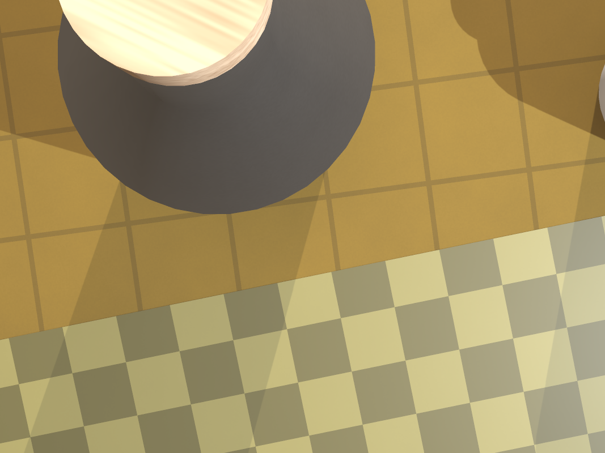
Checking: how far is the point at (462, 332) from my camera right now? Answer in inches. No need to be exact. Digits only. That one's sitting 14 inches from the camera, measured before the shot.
14
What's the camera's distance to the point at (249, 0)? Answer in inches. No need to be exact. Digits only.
5
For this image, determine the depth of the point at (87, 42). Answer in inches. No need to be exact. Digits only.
5
